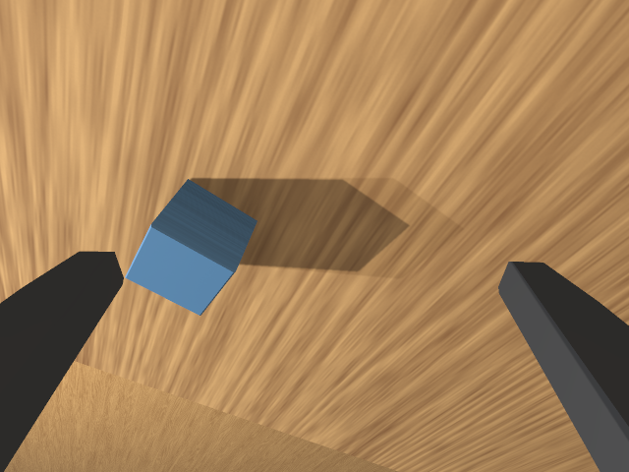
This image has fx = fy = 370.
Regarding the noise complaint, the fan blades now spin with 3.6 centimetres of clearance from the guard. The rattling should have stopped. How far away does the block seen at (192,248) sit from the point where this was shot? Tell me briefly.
The depth at the block seen at (192,248) is 15.1 centimetres.
